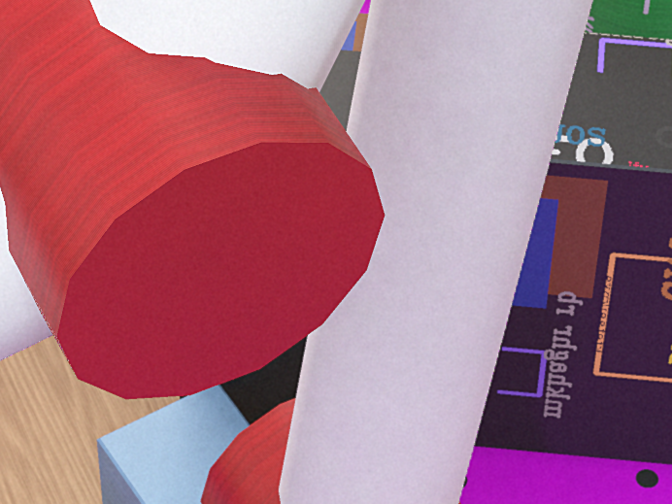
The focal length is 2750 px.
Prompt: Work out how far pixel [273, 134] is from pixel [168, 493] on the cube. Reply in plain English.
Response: Around 0.483 meters, point to point.

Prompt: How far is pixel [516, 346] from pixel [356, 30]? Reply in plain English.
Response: Straight line: 0.125 meters.

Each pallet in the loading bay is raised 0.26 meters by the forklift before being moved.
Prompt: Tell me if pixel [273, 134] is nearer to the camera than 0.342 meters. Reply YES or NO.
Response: NO

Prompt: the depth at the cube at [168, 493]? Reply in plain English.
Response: It's about 0.919 meters away.

